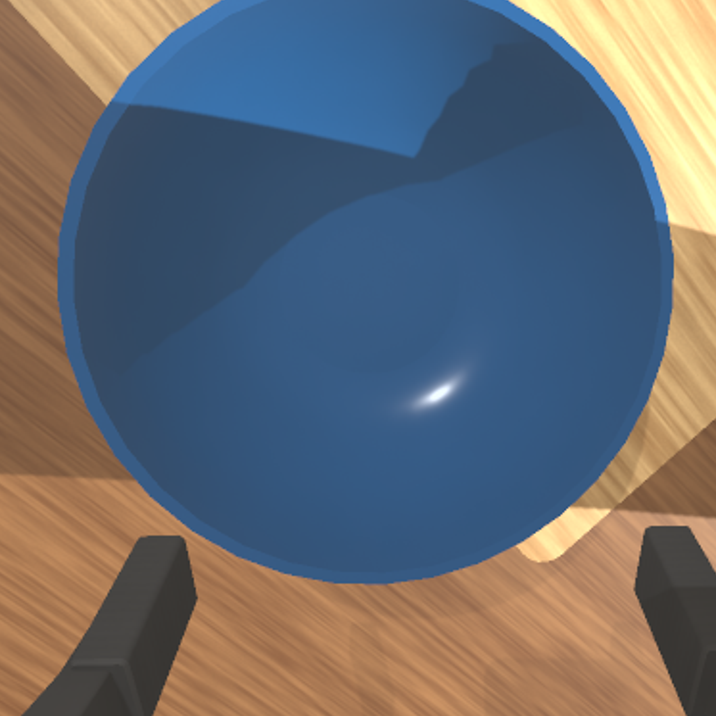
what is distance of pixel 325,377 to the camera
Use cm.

about 19.3 centimetres

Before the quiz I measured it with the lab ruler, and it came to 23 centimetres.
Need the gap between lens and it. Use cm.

23 centimetres

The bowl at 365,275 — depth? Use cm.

about 22.5 centimetres

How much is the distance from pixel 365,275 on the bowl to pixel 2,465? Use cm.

about 13.9 centimetres

